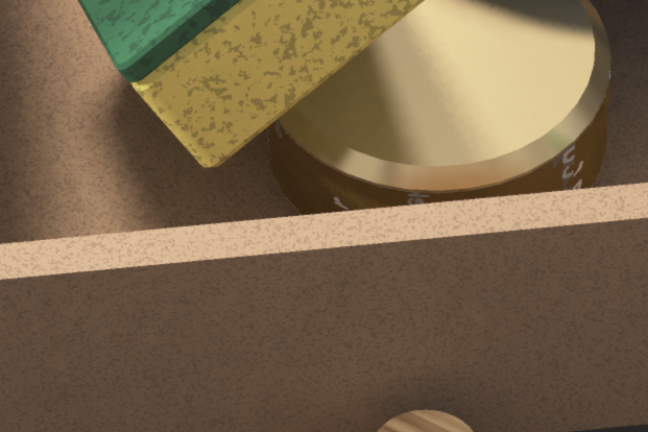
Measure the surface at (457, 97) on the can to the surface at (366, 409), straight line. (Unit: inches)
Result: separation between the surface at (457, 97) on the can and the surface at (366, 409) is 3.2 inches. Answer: Straight line: 3.2 inches.
